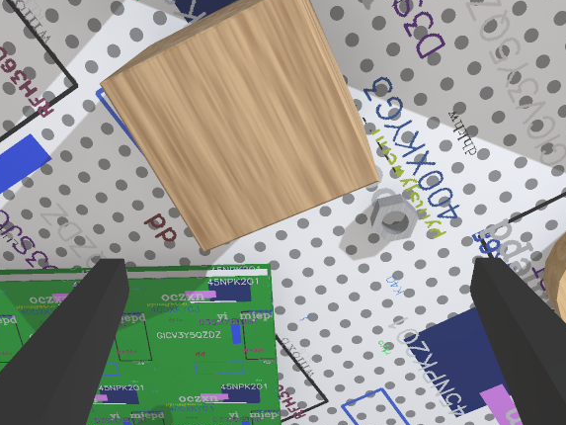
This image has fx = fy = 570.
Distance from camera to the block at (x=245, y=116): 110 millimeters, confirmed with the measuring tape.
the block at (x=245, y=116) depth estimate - 110 millimeters.
